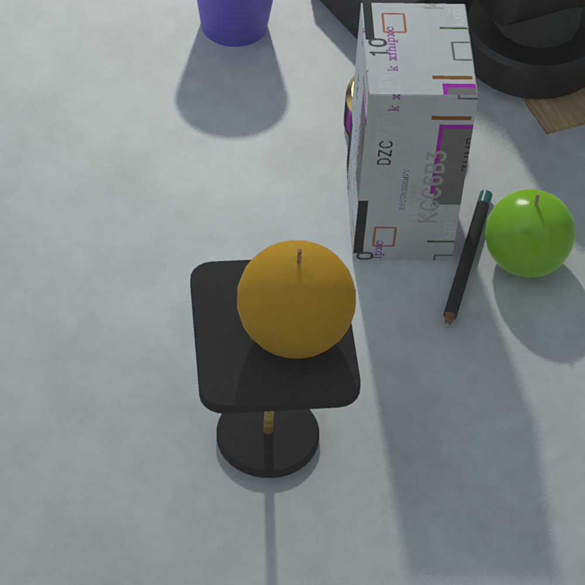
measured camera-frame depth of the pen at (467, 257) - 127.3 cm
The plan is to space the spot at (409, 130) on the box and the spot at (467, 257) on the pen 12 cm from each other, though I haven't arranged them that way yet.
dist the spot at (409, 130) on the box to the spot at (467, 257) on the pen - 12.9 cm
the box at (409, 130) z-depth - 118.4 cm
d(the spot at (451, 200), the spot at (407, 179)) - 3.8 cm
